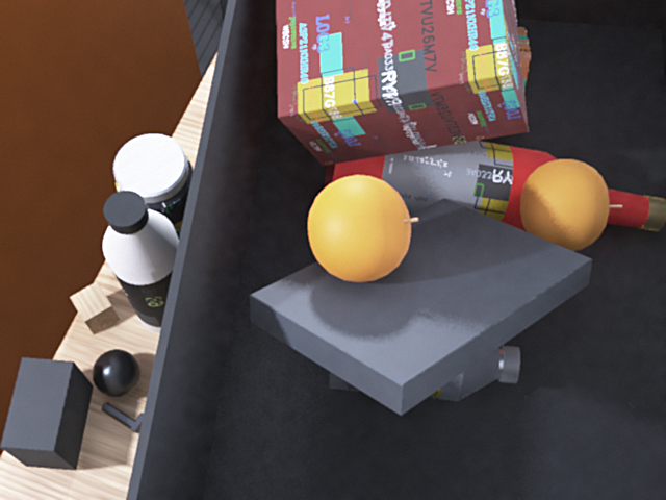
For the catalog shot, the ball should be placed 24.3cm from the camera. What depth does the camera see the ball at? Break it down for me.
True size ~ 3.8 cm
Endpoints: (92, 372), (139, 372)
Size in the image = 139 - 92 = 47 px
Focal length ~ 920 px
Distance = focal length * true size / size in the image = 920 * 3.8 / 47 = 74.4 cm
